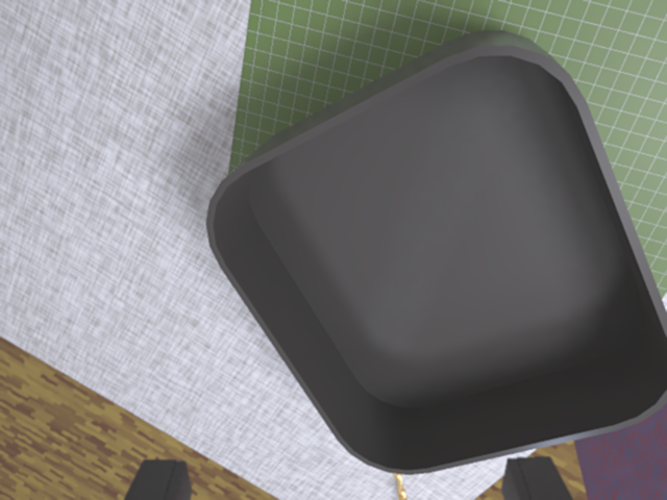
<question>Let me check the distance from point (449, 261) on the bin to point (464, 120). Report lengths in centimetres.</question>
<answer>10.4 cm.</answer>
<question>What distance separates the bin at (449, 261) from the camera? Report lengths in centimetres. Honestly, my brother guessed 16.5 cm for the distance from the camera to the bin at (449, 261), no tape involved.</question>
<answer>40.8 cm.</answer>
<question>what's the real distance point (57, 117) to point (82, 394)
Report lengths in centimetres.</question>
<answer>157.6 cm.</answer>
